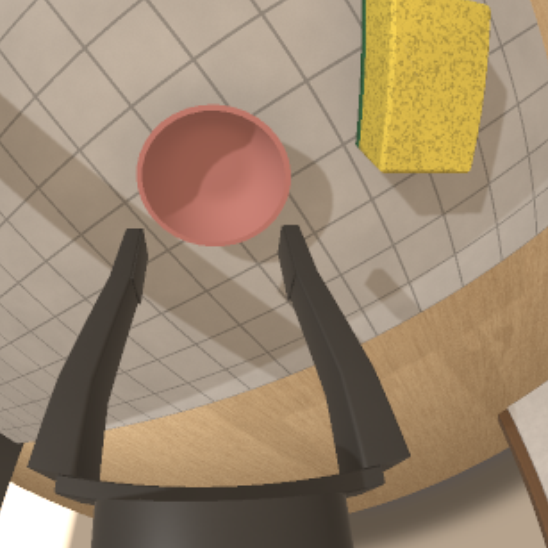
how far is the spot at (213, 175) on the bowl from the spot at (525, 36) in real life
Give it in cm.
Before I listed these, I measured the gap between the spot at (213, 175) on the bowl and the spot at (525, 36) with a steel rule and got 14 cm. 14
